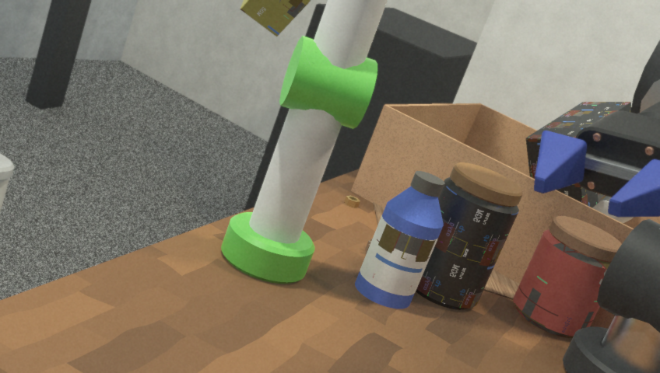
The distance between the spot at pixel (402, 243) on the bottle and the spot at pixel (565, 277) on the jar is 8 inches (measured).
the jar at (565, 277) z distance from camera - 40 inches
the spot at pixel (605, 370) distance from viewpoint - 36 inches
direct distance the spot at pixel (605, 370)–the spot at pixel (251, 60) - 150 inches
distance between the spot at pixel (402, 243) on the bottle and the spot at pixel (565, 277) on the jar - 8 inches
